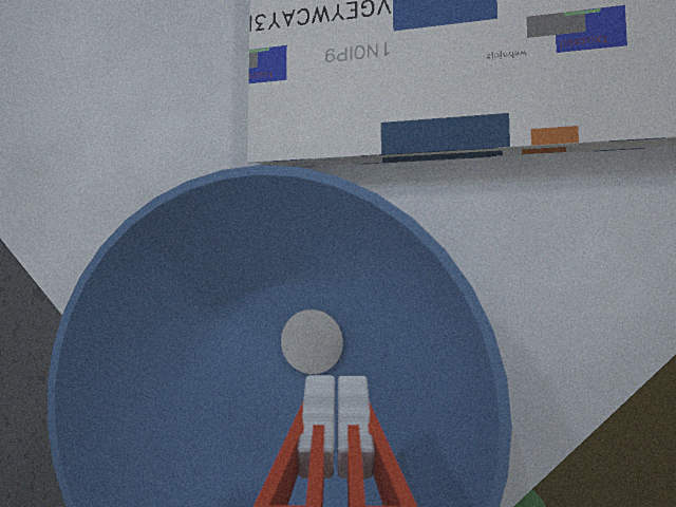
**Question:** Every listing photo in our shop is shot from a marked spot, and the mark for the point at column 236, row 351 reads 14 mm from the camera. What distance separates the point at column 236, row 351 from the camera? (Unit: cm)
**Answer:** Roughly 14 cm. The 14 mm figure must have the wrong number or unit.

